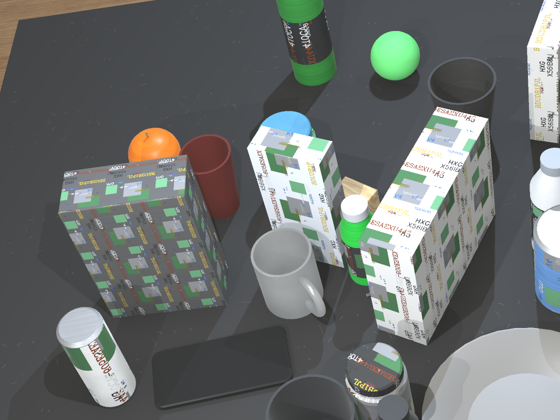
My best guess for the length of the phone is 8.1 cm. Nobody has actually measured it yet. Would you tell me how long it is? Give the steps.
Distance ≈ 128.9 cm
Opposite edges: (153, 382), (289, 353)
Size in the image = √((289 − 153)² + (382 − 353)²) = 139 px
Focal length ≈ 1130 px
Real size = distance × size in the image / focal length = 128.9 × 139 / 1130 = 15.9 cm
